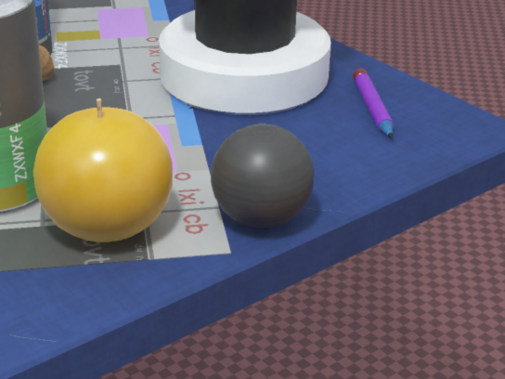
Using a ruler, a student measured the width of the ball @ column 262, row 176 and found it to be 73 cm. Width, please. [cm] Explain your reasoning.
73 cm can't be right, so I'll go by the picture.
Depth ≈ 53.8 cm
Endpoints: (211, 176), (313, 176)
Size in pixels = 313 - 211 = 102 px
Focal length ≈ 1010 px
True size = depth · size in pixels / focal length = 53.8 · 102 / 1010 = 5.4 cm
